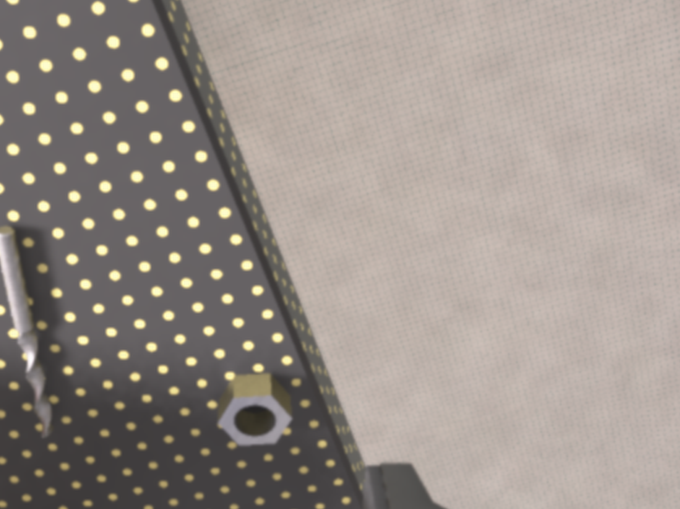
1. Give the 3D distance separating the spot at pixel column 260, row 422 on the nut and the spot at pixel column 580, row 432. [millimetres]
~1296 millimeters
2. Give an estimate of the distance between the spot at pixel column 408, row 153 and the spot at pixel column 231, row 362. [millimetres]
I'd say 937 millimeters.
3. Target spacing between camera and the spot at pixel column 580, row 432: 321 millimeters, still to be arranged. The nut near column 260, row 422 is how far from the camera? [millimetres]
The camera is 280 millimeters from the nut near column 260, row 422.
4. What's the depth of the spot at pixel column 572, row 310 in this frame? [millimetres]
It's 1354 millimeters away.
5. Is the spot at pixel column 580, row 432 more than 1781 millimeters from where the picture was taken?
No
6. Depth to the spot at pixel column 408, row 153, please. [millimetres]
Its depth is about 1185 millimeters.
